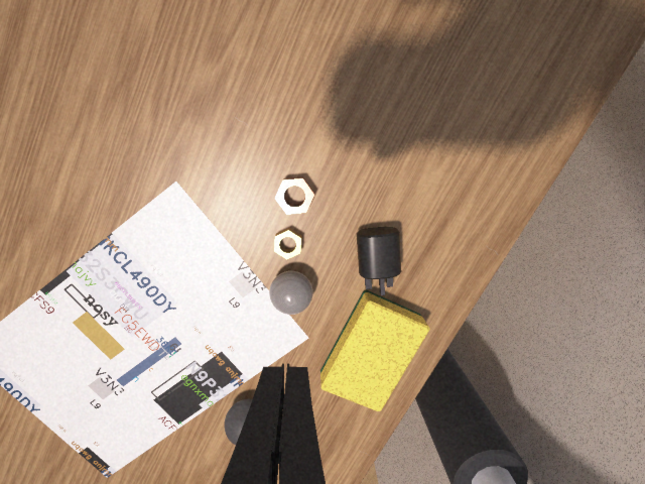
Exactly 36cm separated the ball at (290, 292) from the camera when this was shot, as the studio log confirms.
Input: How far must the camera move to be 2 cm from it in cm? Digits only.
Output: 34
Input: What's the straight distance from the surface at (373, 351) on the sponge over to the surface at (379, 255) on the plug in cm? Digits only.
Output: 10.1
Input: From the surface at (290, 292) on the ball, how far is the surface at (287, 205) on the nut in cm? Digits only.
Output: 8.2
